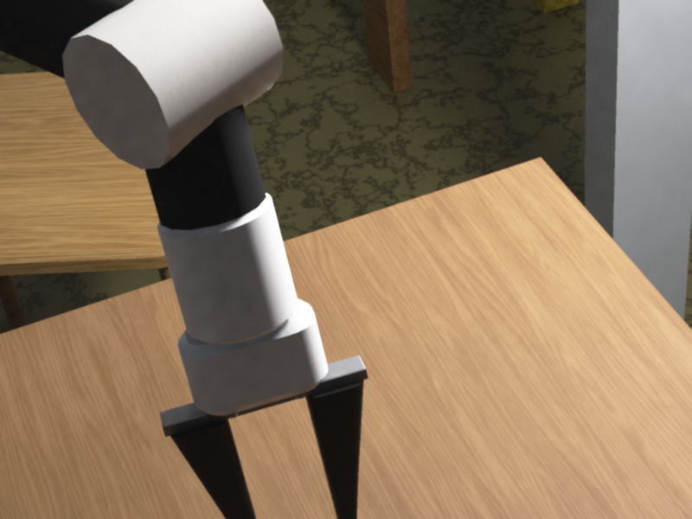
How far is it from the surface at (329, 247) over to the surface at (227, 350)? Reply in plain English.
Roughly 0.461 m in a straight line.

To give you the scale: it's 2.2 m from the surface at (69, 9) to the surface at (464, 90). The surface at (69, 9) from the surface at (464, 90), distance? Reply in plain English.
2.2 m

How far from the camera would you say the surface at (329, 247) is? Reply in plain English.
1.164 m from the camera.

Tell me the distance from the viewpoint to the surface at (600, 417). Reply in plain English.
That's 1.004 m.

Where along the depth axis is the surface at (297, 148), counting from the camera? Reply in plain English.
2.744 m.

